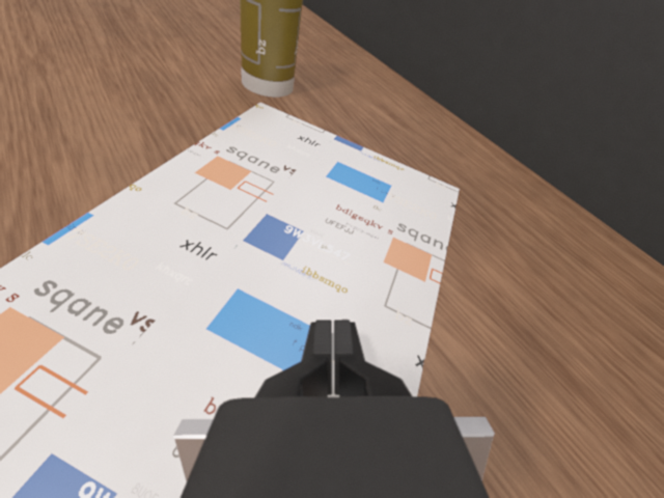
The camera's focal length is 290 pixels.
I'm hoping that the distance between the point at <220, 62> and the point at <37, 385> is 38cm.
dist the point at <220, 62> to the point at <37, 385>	34cm
